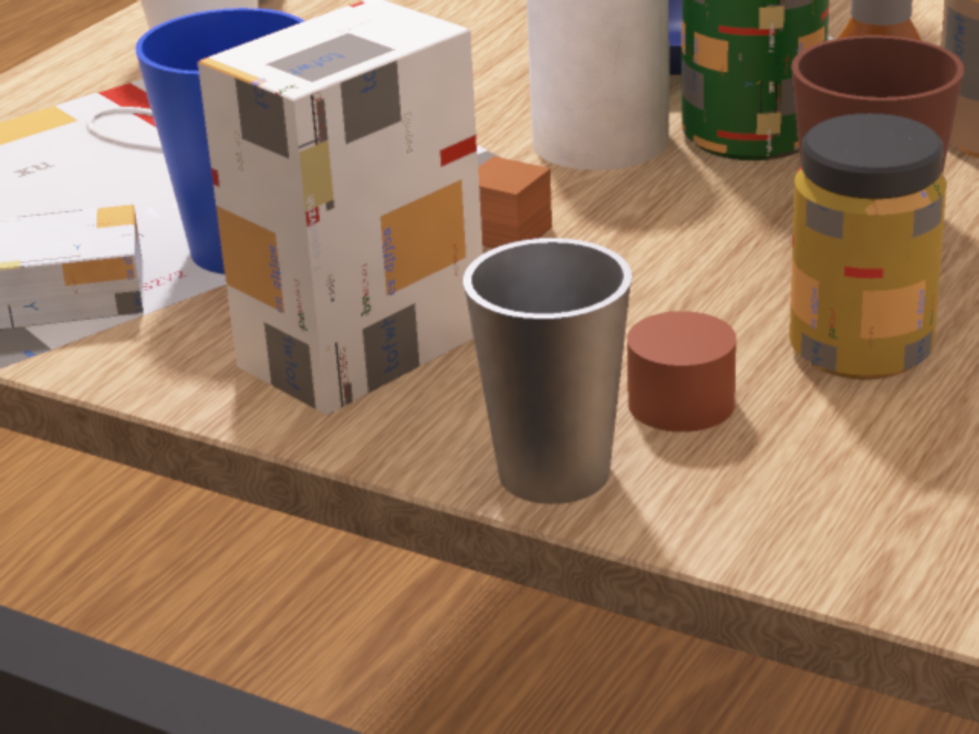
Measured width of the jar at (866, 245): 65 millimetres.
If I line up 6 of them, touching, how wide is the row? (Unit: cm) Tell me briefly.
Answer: It works out to 39 cm.
